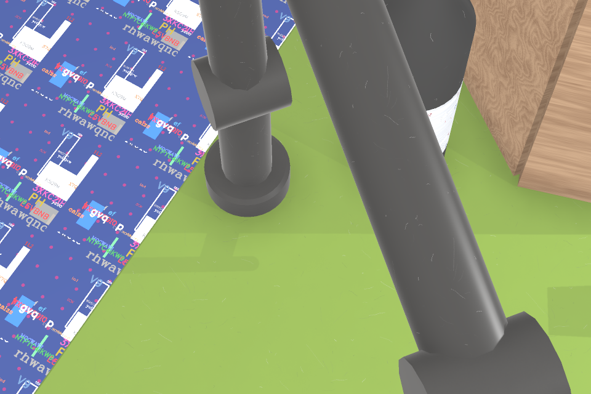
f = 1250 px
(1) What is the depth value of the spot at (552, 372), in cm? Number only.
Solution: 60.9
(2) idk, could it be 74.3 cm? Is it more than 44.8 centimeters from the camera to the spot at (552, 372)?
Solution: Yes.
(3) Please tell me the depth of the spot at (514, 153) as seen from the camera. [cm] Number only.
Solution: 119.6
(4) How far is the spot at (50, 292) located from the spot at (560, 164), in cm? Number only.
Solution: 91.5
